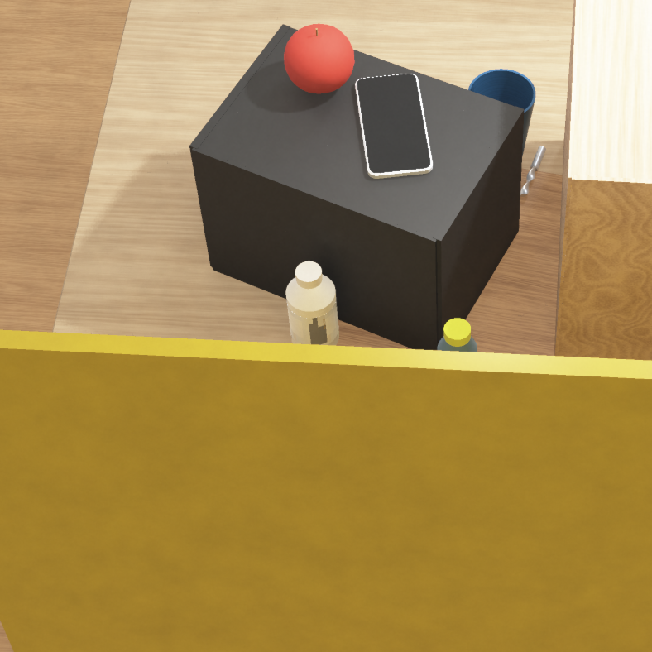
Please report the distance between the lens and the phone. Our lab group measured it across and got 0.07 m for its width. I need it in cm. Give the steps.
Actual size = 7.0 cm (your figure)
Edges: (362, 130), (424, 121)
Apparent size = √((424 − 362)² + (130 − 121)²) = 63 px
Focal length ≈ 1820 px
Distance from the camera = focal length × actual size / apparent size = 1820 × 7.0 / 63 = 202.2 cm
